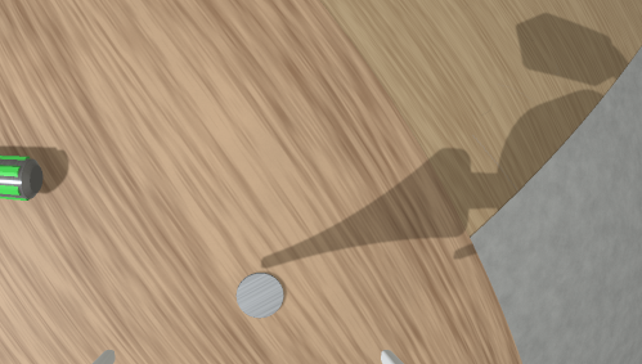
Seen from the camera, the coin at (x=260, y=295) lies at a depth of 175 millimeters.
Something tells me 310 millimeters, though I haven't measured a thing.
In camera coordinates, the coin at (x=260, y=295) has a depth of 175 millimeters.
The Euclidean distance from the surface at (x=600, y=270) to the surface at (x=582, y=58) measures 1268 millimeters.
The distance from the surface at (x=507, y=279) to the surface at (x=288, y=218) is 1039 millimeters.
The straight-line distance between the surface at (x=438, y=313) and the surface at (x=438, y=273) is 22 millimeters.
